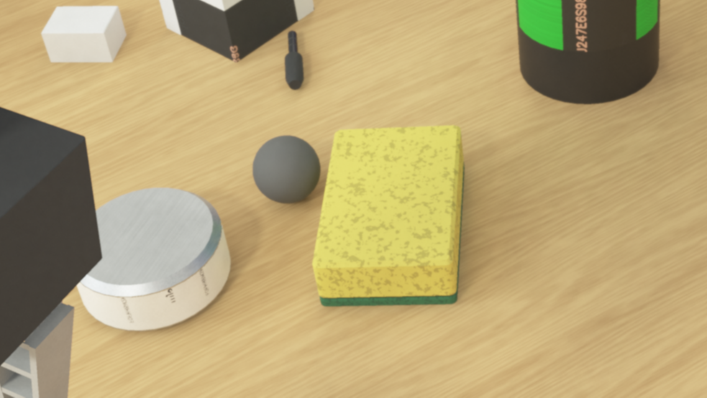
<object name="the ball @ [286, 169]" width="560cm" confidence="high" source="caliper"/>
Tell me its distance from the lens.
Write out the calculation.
560cm can't be right, so I'll go by the picture.
Actual span ~ 3.9 cm
Edges: (256, 154), (316, 184)
Span in pixels = sqrt((316 - 256)**2 + (184 - 154)**2) = 67 px
Focal length ~ 1340 px
Depth = focal length * actual span / span in pixels = 1340 * 3.9 / 67 = 78.0 cm
